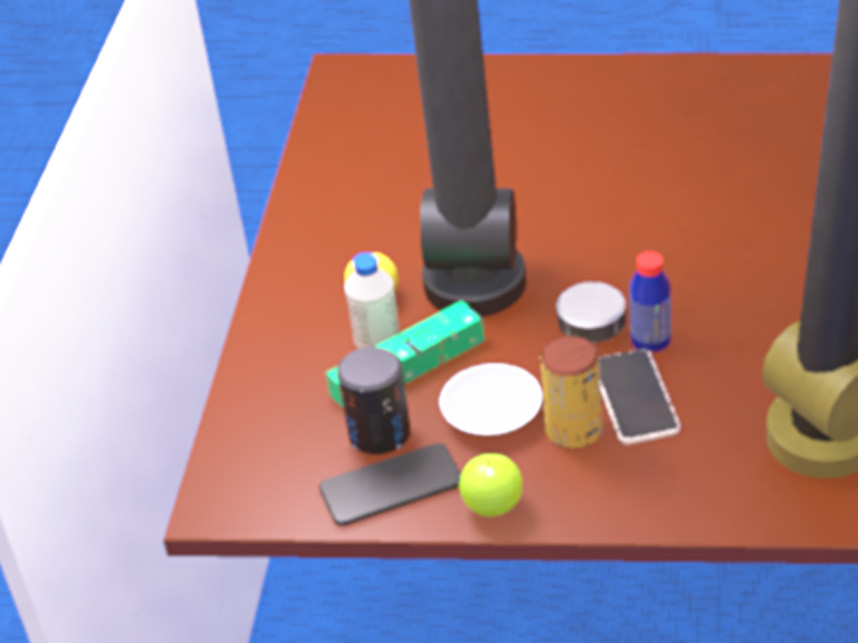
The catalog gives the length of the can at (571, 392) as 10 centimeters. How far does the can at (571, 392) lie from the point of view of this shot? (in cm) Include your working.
True span ≈ 10.0 cm, as given
Edge pixels: (568, 336), (576, 446)
Span in the image = √((576 - 568)² + (446 - 336)²) = 110 px
Focal length ≈ 1780 px
Distance = focal length · true span / span in the image = 1780 · 10.0 / 110 = 161.8 cm
